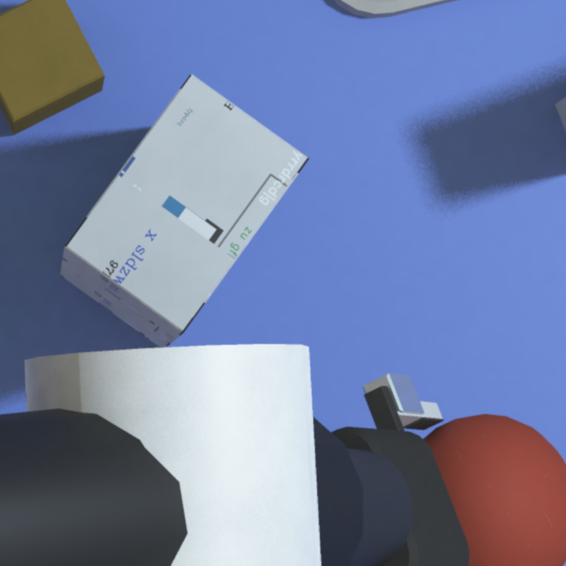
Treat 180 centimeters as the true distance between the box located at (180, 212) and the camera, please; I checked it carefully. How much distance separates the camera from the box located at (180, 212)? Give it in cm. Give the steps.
Depth = 180.0 cm (given)
No estimate is needed, so the answer is 180.0 cm.
